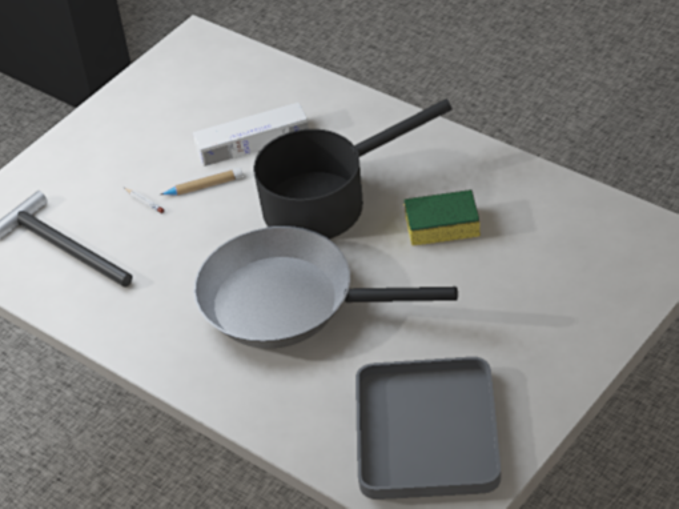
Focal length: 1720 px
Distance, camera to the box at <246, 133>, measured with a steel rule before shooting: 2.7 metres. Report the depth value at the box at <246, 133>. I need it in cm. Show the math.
Distance ≈ 270.0 cm (from the question)
No estimate is needed, so the answer is 270.0 cm.
